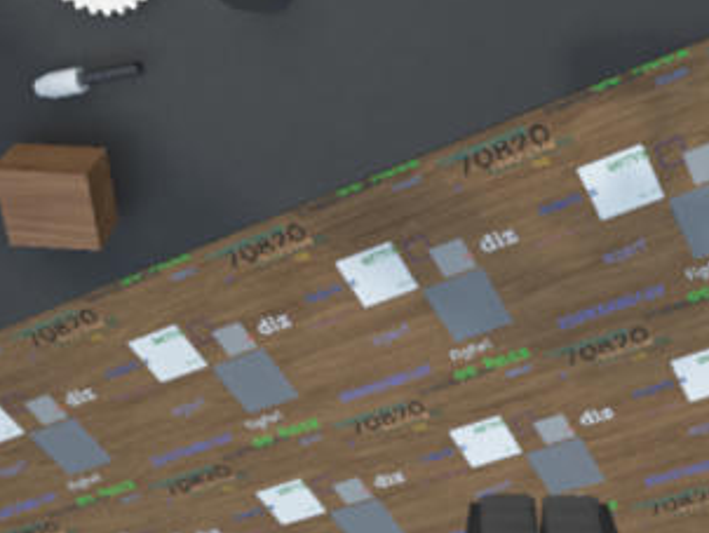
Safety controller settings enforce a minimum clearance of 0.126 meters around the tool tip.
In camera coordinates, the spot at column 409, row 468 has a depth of 1.548 meters.
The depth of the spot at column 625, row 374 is 1.367 meters.
